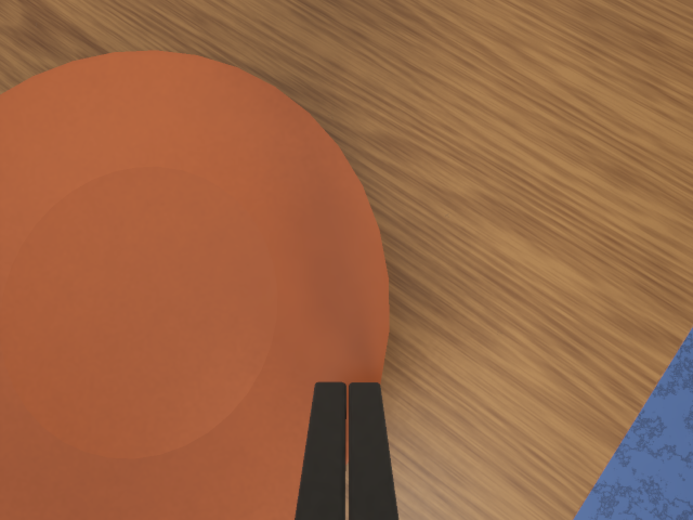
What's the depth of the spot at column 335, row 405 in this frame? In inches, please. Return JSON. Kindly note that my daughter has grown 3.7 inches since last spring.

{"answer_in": 4.8}

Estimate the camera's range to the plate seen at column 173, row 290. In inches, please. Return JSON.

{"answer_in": 6.9}

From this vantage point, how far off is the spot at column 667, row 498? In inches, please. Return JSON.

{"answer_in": 36.8}

